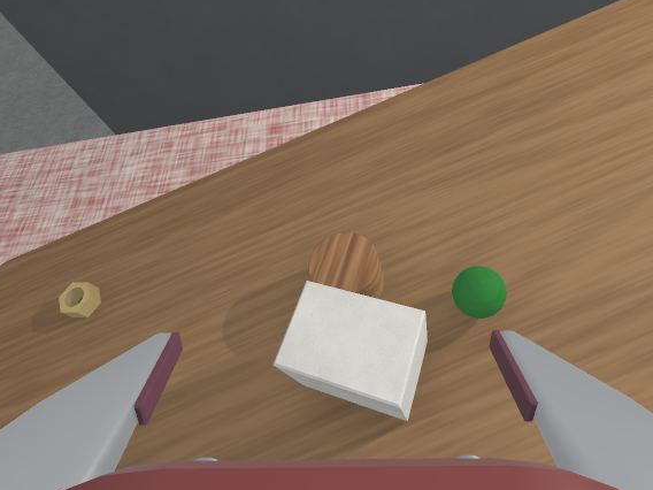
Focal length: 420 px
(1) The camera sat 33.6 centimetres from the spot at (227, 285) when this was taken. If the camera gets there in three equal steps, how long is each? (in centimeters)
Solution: 11.2 centimetres
